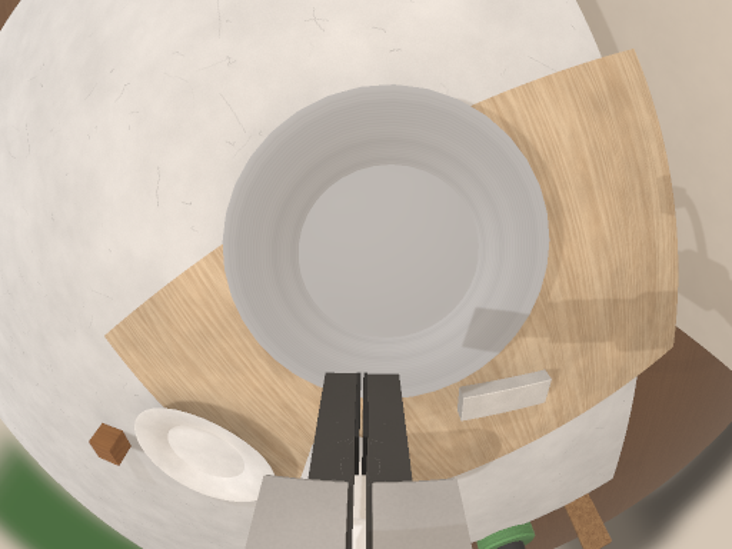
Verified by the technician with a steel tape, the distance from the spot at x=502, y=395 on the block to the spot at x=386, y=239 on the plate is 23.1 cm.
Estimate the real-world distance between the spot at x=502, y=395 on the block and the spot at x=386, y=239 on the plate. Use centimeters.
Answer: 23.1 cm
